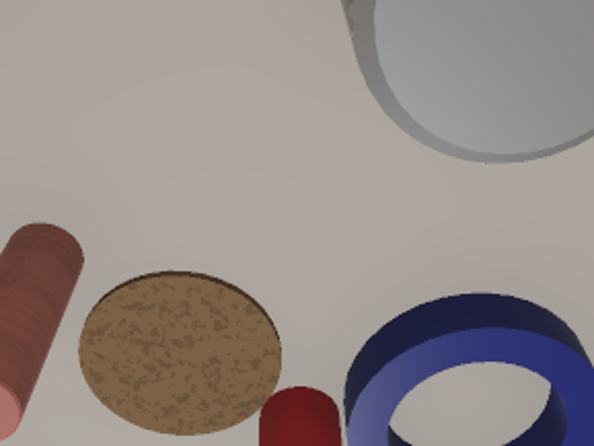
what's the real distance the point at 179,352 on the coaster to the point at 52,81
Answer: 12.5 cm
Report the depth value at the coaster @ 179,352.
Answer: 33.8 cm
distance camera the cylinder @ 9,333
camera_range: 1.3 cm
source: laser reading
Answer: Roughly 25.1 cm. The 1.3 cm figure must have the wrong number or unit.
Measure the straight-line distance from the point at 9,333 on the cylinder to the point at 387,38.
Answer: 16.3 cm
